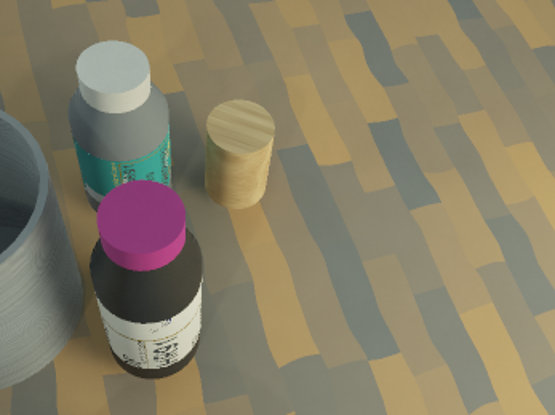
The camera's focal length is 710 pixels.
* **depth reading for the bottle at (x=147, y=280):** 0.26 meters
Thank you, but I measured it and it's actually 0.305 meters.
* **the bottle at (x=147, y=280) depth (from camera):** 0.305 meters
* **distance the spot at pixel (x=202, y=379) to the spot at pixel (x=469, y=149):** 0.25 meters
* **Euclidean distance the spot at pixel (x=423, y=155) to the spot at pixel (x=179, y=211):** 0.248 meters
